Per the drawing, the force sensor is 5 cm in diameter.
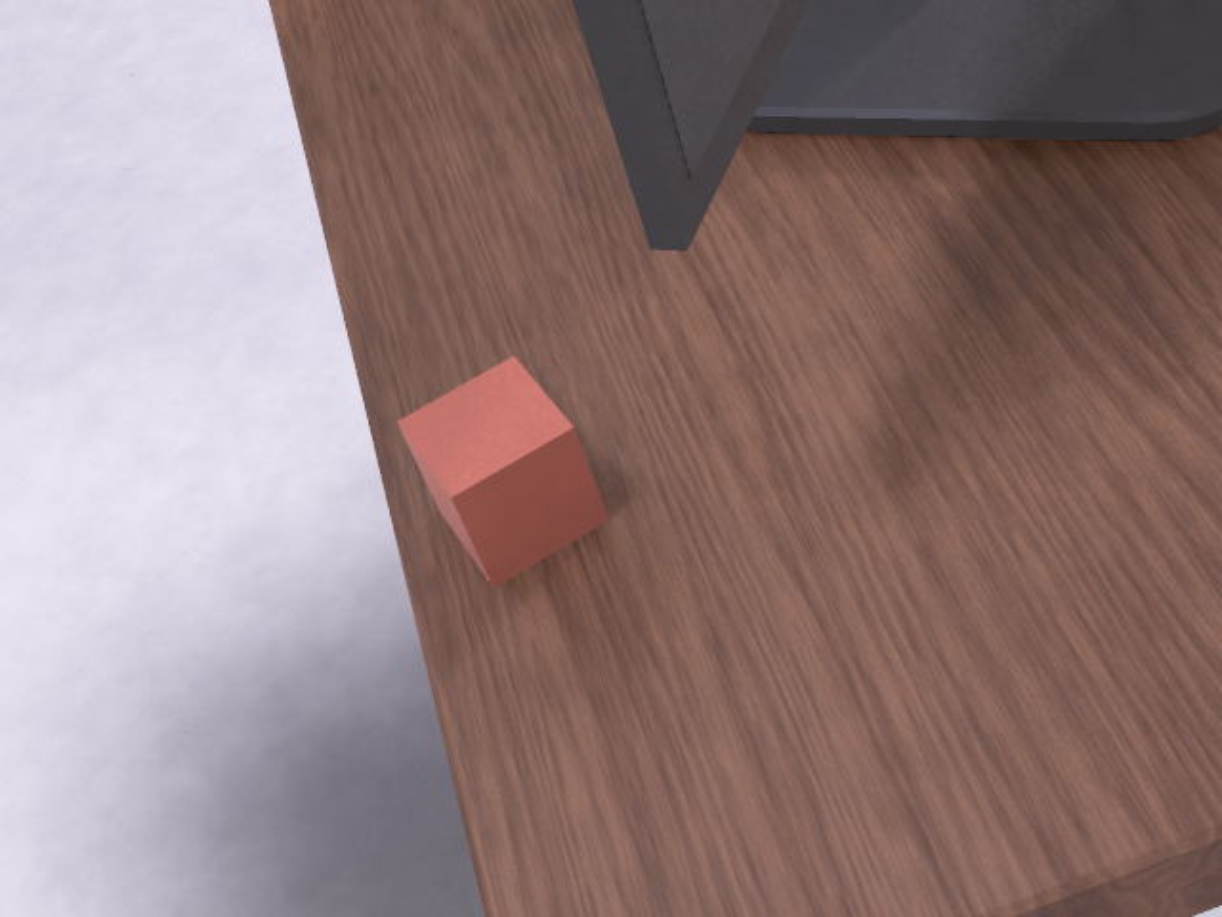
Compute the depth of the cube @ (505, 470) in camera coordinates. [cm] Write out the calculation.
True size ≈ 3.9 cm
Edges: (440, 507), (574, 430)
Size in pixels = sqrt((574 - 440)^2 + (507 - 430)^2) = 155 px
Focal length ≈ 1840 px
Distance from the camera = focal length * true size / size in pixels = 1840 * 3.9 / 155 = 46.3 cm
